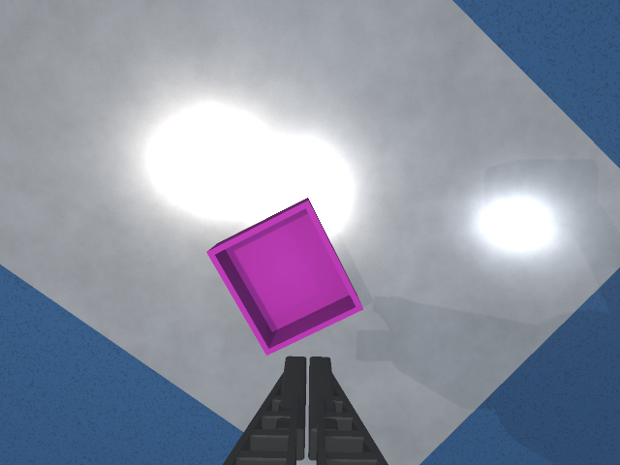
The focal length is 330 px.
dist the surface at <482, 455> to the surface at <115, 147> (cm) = 42
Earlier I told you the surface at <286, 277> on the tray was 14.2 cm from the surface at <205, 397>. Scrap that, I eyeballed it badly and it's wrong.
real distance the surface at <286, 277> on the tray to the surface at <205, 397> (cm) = 13.3
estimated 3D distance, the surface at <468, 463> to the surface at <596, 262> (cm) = 21.7
